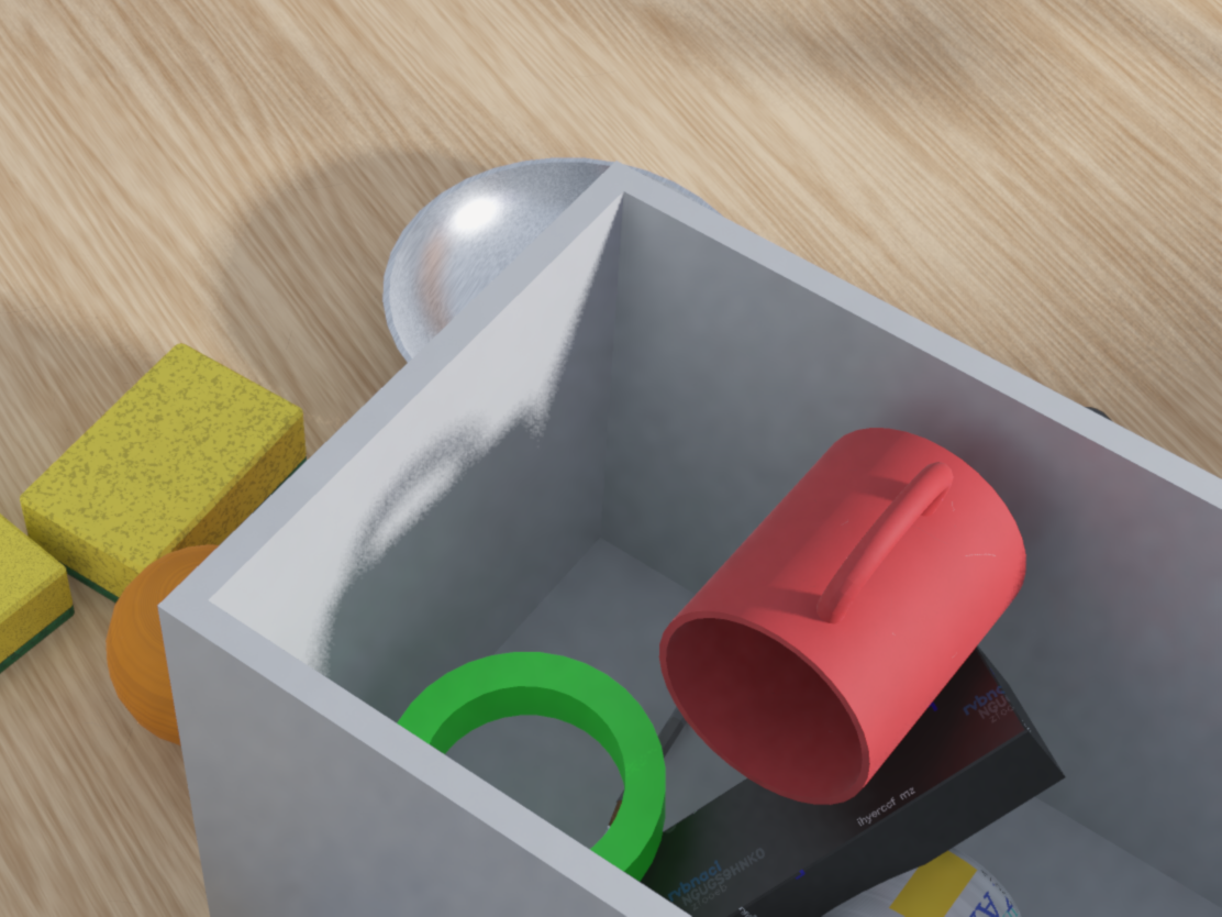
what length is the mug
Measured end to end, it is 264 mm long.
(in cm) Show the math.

Physical size ≈ 26.4 cm (given)
No estimate is needed, so the answer is 26.4 cm.
